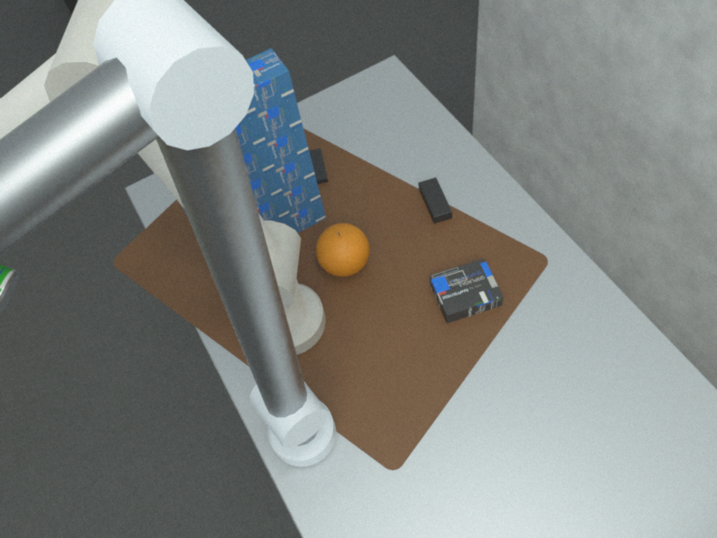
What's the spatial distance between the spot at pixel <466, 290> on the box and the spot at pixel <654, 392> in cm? ~28.9 cm
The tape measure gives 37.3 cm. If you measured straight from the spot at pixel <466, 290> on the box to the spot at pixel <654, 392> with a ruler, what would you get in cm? 37.3 cm
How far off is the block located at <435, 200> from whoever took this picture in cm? ~141.8 cm
